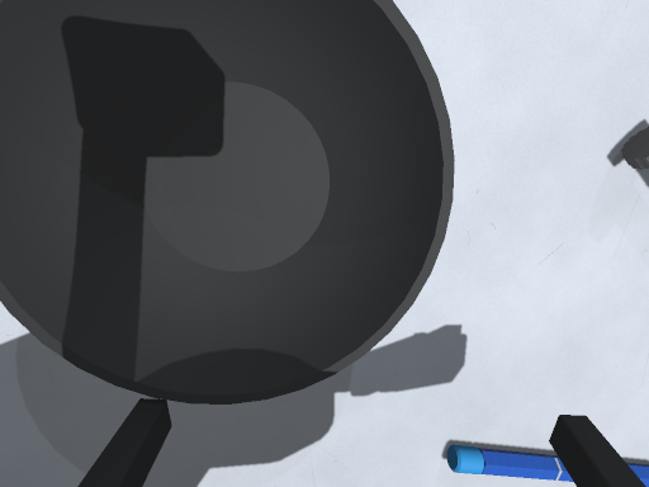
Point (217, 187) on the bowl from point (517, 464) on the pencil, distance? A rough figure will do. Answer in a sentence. The segment joining point (217, 187) on the bowl and point (517, 464) on the pencil has a length of 0.17 m.
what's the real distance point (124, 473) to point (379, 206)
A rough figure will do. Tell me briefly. The distance from point (124, 473) to point (379, 206) is 0.09 m.
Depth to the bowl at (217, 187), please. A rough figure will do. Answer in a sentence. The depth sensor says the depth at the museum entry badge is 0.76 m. Measured from the camera, the bowl at (217, 187) is 0.12 m away.
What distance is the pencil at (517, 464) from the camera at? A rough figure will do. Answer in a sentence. The distance from the camera to the pencil at (517, 464) is 0.16 m.
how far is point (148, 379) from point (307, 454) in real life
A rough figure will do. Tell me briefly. The 3D distance between point (307, 454) and point (148, 379) comes to 0.09 m.
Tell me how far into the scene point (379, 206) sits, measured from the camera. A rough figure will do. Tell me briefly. Point (379, 206) is at a depth of 0.11 m.
